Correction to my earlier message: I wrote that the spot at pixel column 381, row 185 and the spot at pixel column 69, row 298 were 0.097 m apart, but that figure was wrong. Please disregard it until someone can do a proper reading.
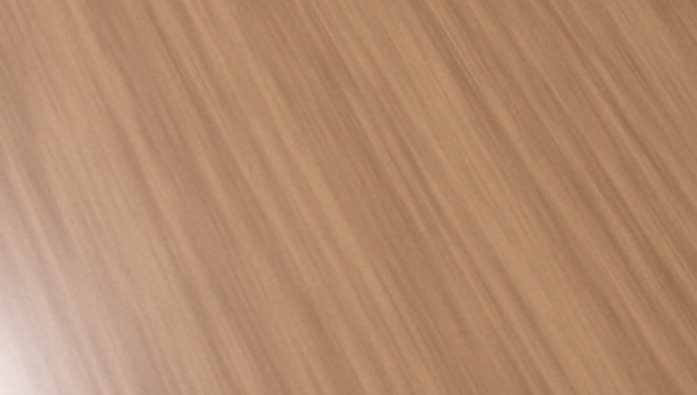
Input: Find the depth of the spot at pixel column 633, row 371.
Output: 0.2 m.
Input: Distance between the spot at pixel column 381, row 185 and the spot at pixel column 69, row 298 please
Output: 0.078 m.
